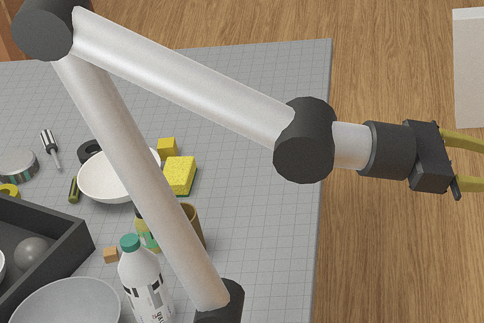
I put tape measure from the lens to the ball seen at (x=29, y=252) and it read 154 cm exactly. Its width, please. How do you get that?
Distance = 154.0 cm (your figure)
Edges: (15, 264), (41, 238)
Size in the image = √((41 − 15)² + (264 − 238)²) = 37 px
Focal length ≈ 870 px
Physical size = distance × size in the image ÷ focal length = 154.0 × 37 ÷ 870 = 6.5 cm
